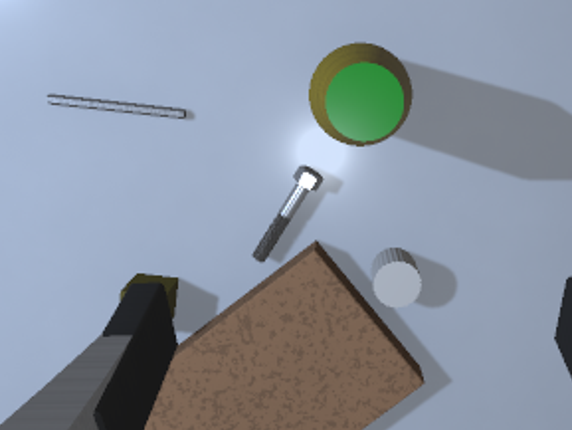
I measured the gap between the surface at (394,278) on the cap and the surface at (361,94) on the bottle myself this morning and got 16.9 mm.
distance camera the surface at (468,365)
36.4 centimeters
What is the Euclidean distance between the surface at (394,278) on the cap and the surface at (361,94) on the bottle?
16.9 mm can't be right. It looks like about 16.9 centimeters.
